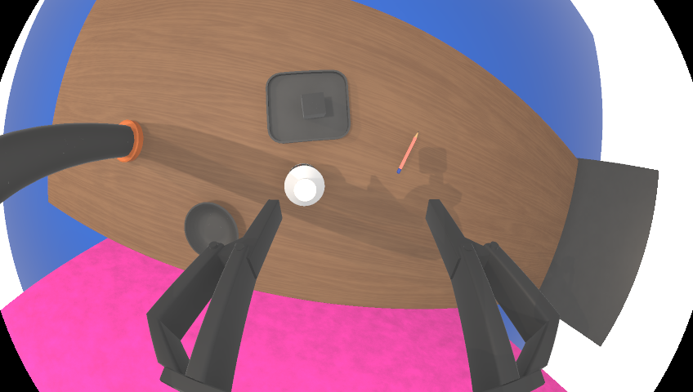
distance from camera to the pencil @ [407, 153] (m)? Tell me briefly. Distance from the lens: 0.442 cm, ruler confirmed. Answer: 0.442 cm can't be right. It looks like about 0.442 metres.
